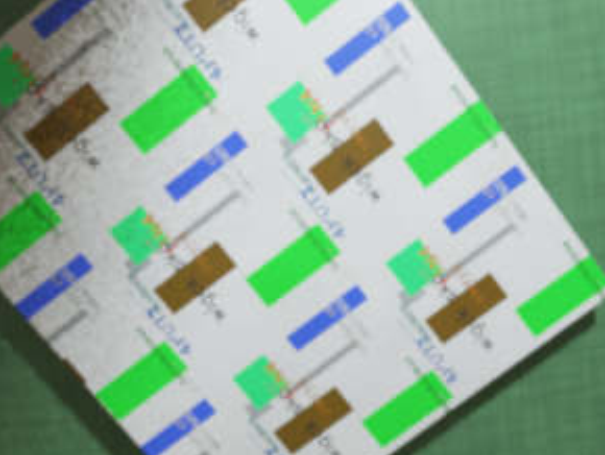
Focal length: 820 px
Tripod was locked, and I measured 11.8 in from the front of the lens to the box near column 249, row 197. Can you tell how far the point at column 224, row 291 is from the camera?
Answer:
The camera depth at the point at column 224, row 291 is 12 in.
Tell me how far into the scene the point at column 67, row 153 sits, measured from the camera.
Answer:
The distance from the camera to the point at column 67, row 153 is 11.5 in.
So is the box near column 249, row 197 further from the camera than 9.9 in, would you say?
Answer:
yes
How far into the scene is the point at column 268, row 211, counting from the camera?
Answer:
The point at column 268, row 211 is at a depth of 11.9 in.
